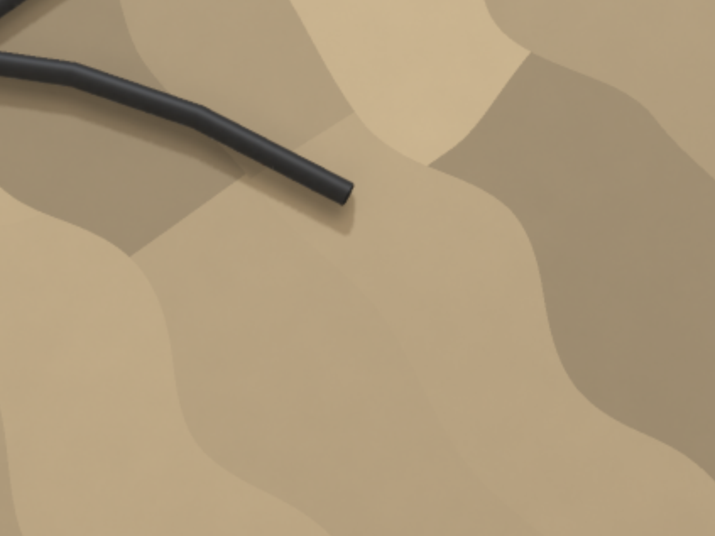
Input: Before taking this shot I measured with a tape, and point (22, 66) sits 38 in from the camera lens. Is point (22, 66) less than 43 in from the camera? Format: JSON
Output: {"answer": true}
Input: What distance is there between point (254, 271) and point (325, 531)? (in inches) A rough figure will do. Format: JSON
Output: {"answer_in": 3}
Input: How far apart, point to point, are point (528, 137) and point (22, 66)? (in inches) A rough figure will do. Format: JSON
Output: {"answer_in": 5}
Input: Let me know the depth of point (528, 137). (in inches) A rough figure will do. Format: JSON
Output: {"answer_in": 38}
